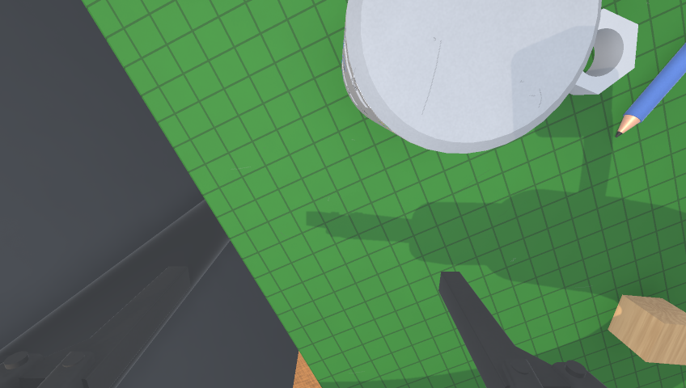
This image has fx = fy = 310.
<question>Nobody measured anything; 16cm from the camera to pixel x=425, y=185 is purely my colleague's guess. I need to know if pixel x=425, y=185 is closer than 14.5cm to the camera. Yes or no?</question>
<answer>no</answer>
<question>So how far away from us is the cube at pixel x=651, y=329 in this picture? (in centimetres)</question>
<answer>21.8</answer>
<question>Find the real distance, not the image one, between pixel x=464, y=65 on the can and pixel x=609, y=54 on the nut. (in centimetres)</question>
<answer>15.7</answer>
